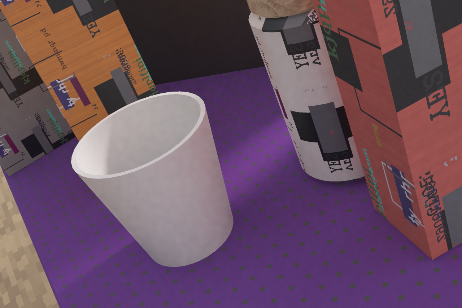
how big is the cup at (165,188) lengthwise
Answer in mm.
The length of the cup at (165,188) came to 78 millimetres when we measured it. 78 millimetres
